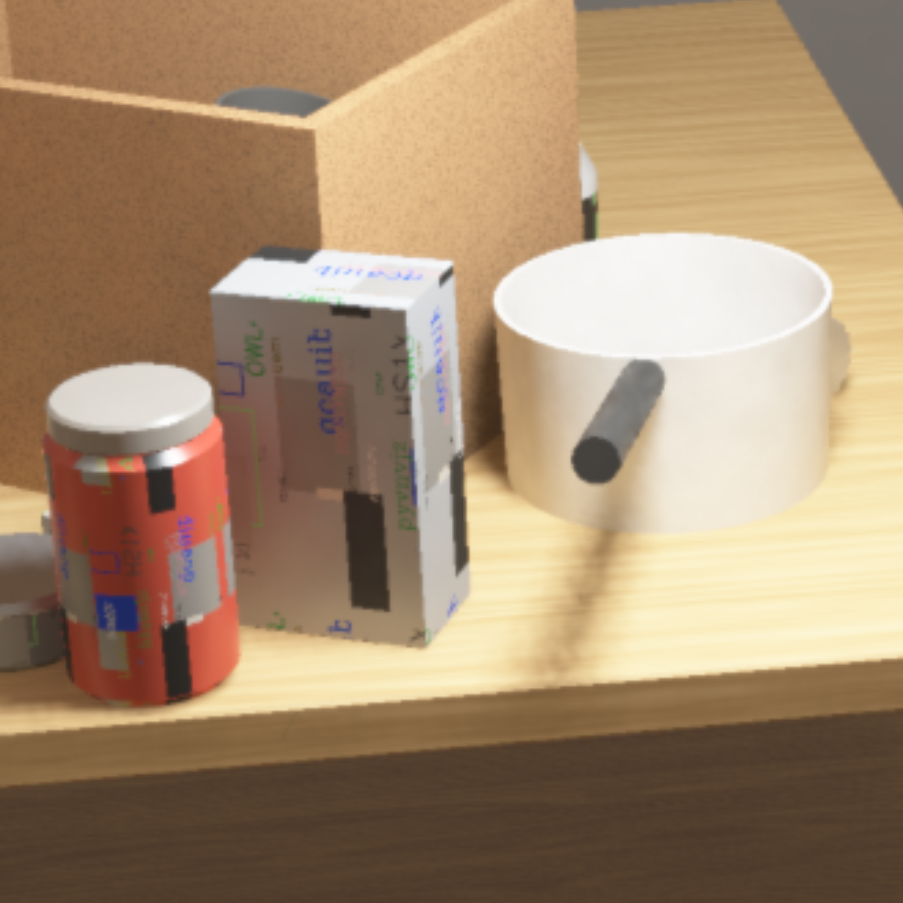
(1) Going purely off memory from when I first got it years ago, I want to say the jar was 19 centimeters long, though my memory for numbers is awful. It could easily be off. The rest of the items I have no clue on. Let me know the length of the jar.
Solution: 15 centimeters
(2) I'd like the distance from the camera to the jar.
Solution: 151 centimeters
